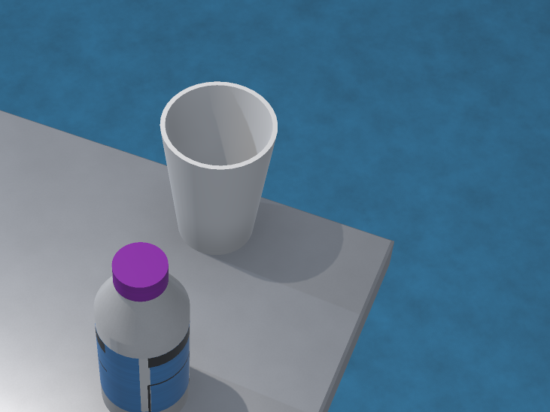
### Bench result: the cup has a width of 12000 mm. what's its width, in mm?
That 12000 mm doesn't fit this picture. I'd estimate 63 mm.

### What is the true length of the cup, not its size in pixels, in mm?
110 mm

